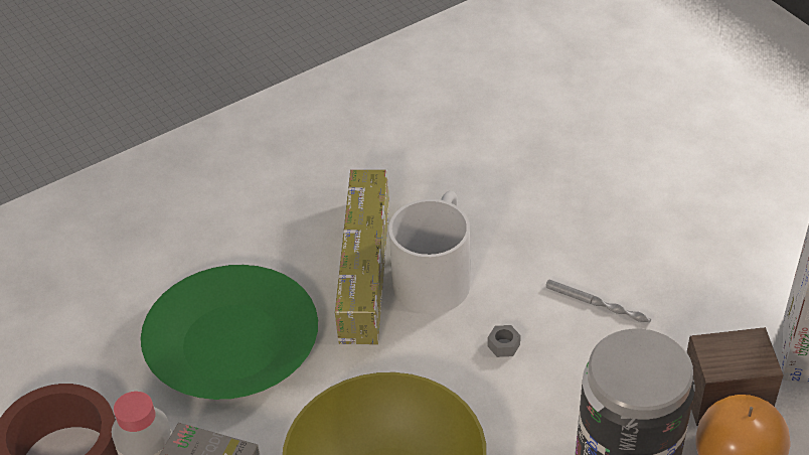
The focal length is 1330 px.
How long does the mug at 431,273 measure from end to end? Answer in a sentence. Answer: The longest visible dimension of the mug at 431,273 is 4.1 in.
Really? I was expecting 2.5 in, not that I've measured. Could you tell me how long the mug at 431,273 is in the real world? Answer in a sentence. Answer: The span of the mug at 431,273 along its longest direction is 4.1 in.
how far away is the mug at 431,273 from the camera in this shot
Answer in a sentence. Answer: The camera depth at the mug at 431,273 is 46.5 in.
